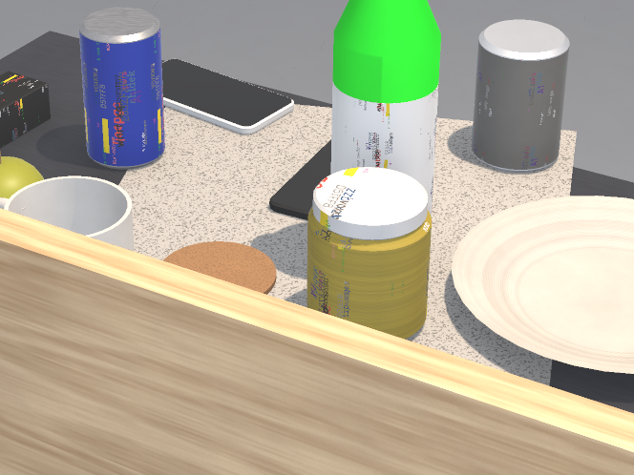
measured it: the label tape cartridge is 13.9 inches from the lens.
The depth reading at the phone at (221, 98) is 57 inches.
